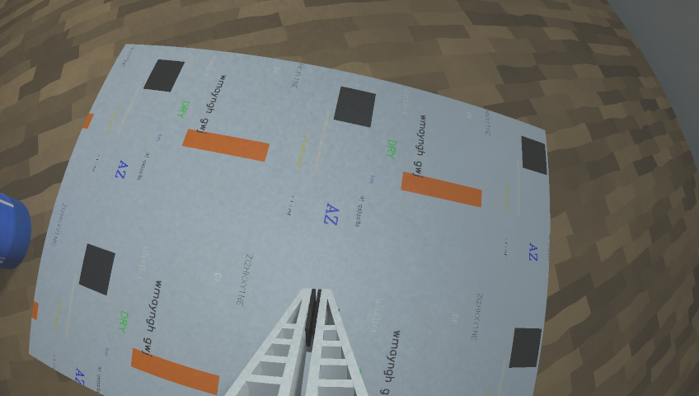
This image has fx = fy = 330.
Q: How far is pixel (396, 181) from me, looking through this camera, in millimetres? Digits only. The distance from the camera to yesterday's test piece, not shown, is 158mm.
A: 172
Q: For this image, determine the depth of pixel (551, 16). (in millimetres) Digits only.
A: 244
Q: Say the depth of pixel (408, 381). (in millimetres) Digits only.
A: 145
